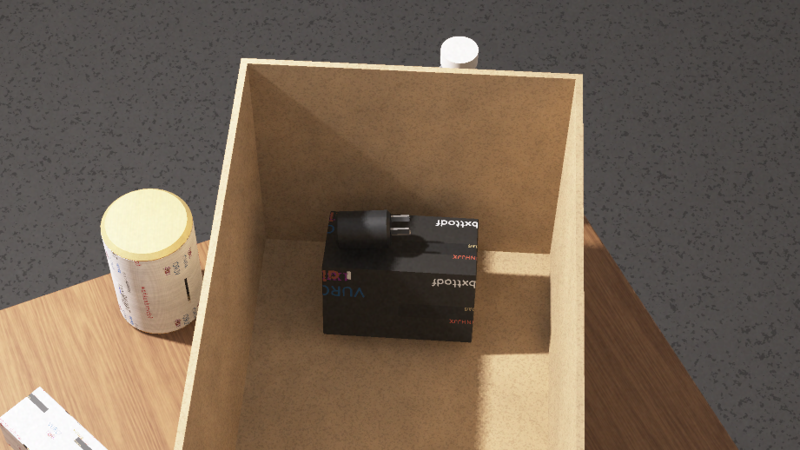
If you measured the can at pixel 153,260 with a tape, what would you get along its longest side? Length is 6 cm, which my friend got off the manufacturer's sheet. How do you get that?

Real size: about 6.0 cm (as stated)
So the length is 6.0 cm.
